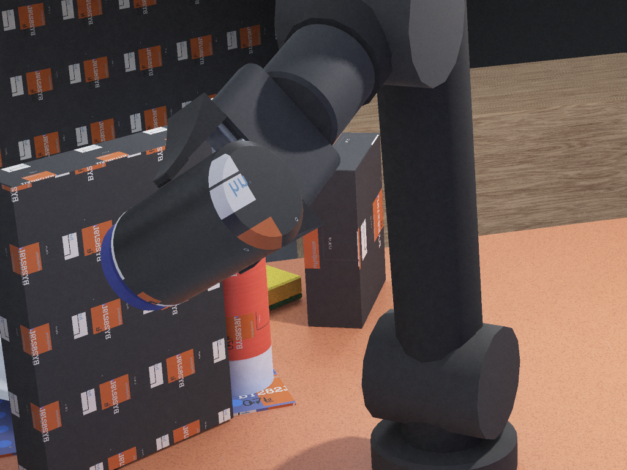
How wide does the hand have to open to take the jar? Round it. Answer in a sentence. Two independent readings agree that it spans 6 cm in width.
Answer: In reality, the jar is 6 cm wide.
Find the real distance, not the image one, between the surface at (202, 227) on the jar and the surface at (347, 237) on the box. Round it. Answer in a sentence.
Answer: In the real scene, the surface at (202, 227) on the jar and the surface at (347, 237) on the box are separated by 66 cm, point to point.
